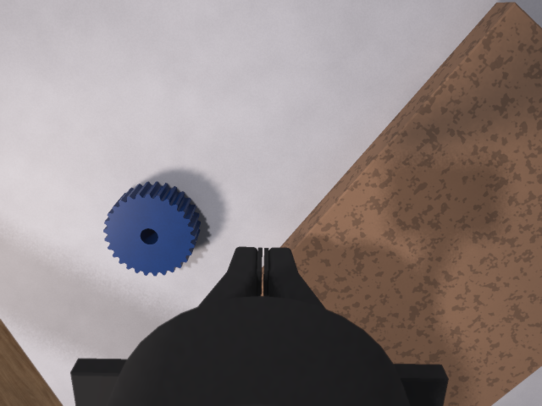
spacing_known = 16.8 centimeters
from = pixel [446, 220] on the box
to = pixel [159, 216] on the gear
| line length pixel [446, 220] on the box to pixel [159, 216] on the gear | 16.8 centimeters |
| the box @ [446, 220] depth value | 27.8 centimeters |
